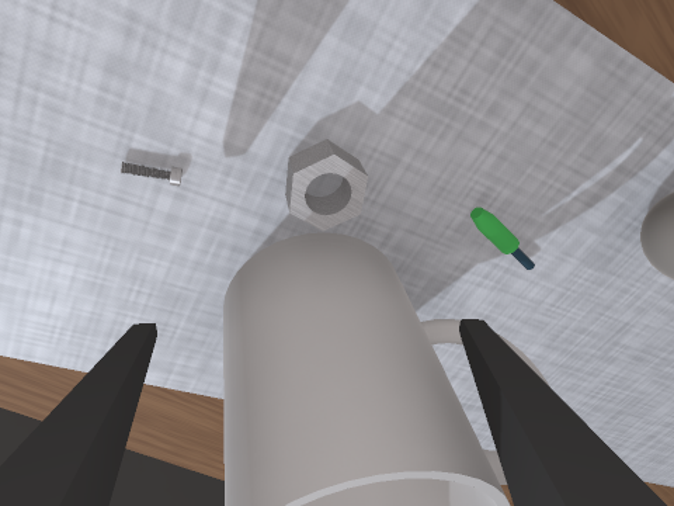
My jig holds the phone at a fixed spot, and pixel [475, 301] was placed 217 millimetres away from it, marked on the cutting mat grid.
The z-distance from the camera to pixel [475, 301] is 217 millimetres.
